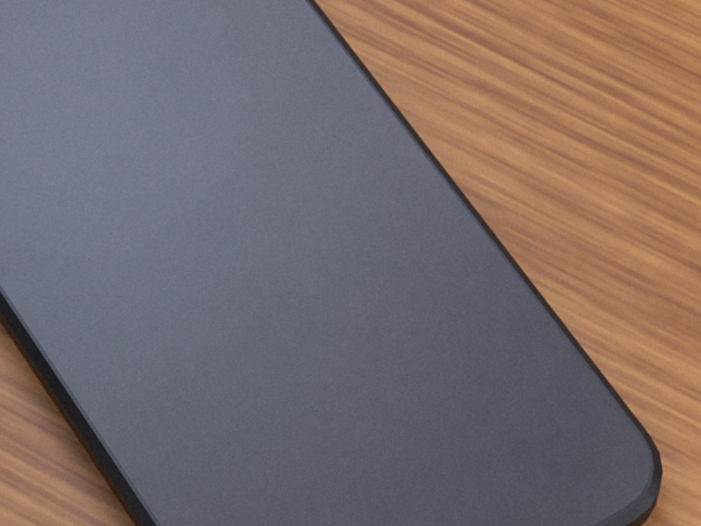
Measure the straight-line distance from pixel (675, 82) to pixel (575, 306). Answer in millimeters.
47
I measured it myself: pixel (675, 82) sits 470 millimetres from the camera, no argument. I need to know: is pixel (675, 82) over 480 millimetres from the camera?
No
